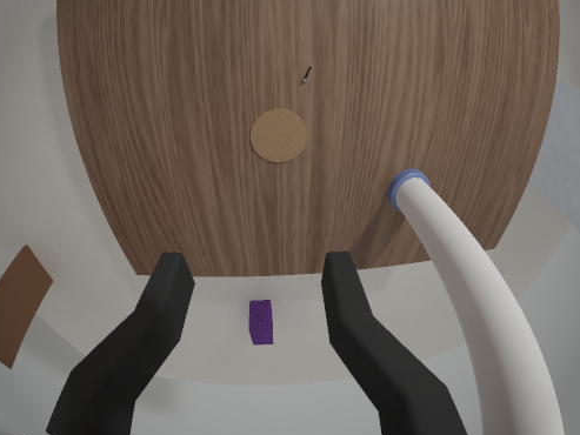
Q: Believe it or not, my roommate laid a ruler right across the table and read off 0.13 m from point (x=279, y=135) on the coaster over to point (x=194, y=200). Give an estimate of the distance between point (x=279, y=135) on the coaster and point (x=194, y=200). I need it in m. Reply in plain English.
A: Straight line: 0.13 m.
